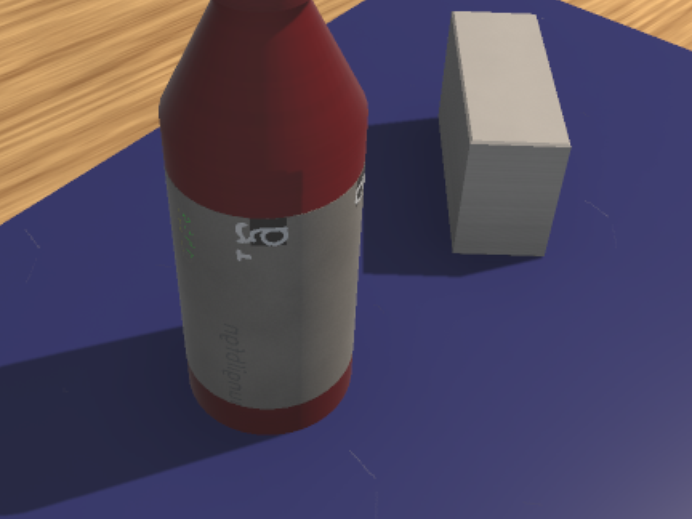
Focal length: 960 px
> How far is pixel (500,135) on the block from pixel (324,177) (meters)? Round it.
0.12 m
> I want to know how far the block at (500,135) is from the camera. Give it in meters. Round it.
0.37 m
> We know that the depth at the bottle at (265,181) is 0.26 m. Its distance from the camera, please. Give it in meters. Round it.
0.26 m
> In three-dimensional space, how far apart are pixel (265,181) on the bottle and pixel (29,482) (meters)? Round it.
0.14 m
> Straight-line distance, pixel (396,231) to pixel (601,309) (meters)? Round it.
0.09 m
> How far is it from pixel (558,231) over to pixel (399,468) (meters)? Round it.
0.14 m
